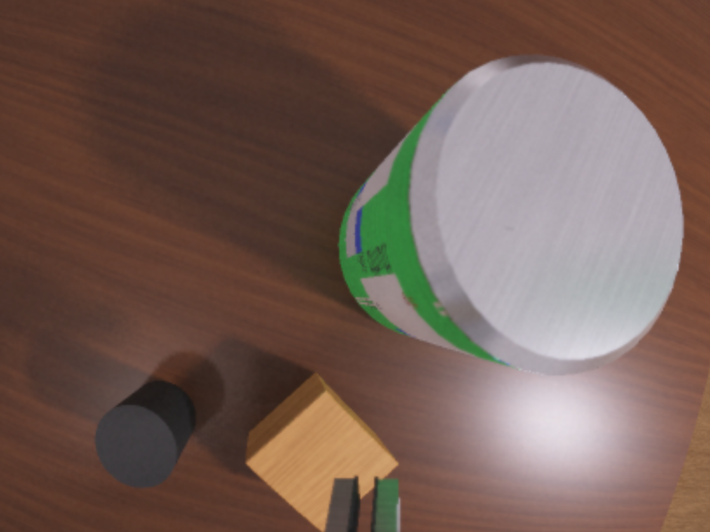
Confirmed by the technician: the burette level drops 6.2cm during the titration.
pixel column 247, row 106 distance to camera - 19.4cm
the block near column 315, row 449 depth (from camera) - 15.5cm
